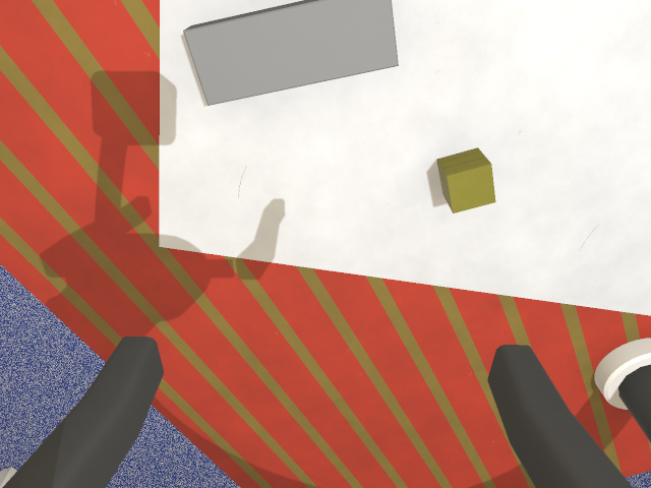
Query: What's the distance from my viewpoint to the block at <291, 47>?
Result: Roughly 306 millimeters.
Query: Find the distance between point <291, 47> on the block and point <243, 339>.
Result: Straight line: 292 millimeters.
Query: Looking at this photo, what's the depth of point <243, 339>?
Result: Close to 480 millimeters.
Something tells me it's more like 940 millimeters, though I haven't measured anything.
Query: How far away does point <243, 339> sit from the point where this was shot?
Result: Its depth is about 480 millimeters.
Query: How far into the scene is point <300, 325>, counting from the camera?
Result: I'd estimate 473 millimeters.
